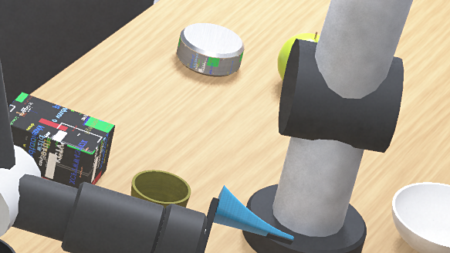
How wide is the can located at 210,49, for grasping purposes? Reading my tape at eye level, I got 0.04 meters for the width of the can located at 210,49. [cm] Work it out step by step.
True size = 4.0 cm (as stated)
Answer: 4.0 cm
